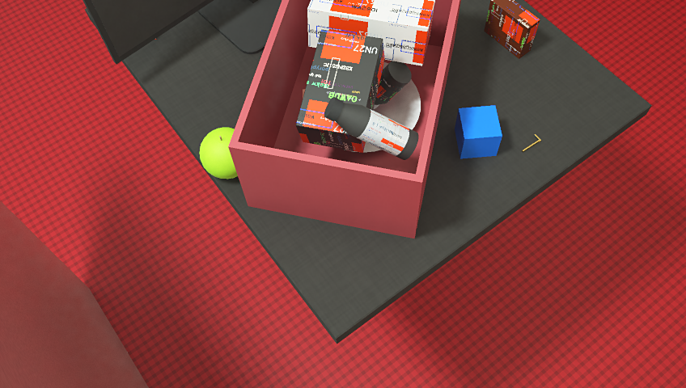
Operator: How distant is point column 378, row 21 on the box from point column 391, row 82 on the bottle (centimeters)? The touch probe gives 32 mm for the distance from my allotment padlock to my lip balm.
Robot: Around 9.6 centimeters, point to point.
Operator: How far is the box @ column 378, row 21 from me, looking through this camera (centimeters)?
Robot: The camera is 100.4 centimeters from the box @ column 378, row 21.
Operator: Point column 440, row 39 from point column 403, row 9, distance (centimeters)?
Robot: About 17.3 centimeters apart.
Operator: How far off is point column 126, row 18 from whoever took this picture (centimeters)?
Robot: Roughly 104.5 centimeters from the viewpoint.
